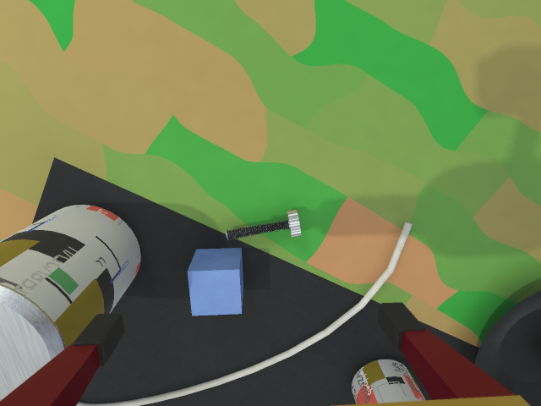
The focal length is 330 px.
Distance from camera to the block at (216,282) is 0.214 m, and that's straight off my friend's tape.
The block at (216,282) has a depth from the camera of 0.214 m.
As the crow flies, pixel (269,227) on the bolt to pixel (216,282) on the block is 0.05 m.
